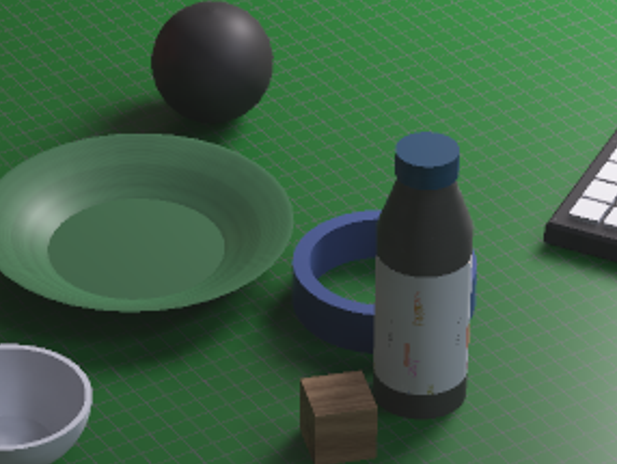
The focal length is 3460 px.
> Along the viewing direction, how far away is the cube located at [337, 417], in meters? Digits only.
1.63
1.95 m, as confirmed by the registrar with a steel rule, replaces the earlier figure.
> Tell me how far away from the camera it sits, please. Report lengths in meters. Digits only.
1.95
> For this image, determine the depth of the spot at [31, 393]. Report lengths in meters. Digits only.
2
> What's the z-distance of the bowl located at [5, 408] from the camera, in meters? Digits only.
2
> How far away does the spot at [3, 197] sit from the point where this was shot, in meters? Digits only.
2.15
